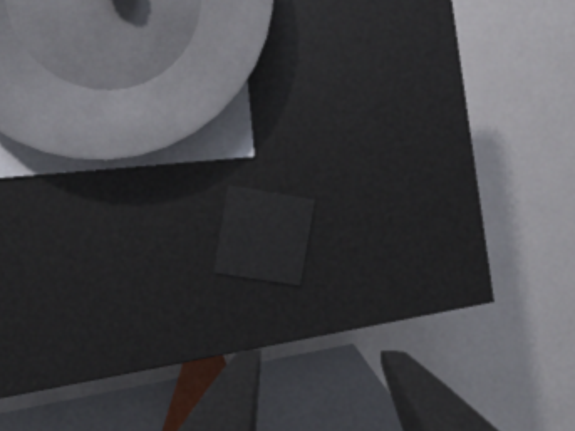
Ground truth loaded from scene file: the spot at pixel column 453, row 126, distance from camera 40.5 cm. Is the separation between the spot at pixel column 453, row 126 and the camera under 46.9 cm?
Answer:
Yes
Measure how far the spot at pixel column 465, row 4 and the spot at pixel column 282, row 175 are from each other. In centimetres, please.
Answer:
103.5
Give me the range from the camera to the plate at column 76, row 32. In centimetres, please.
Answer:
35.5
